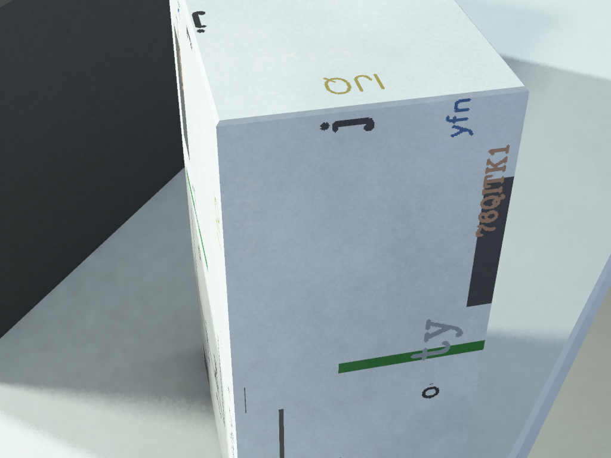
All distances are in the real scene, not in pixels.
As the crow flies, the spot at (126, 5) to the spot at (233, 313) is 19.6 cm.
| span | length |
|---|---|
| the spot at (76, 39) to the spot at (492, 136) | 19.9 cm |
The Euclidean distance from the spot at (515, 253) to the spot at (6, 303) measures 20.7 cm.
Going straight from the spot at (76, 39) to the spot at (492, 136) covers 19.9 cm.
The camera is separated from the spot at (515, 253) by 39 cm.
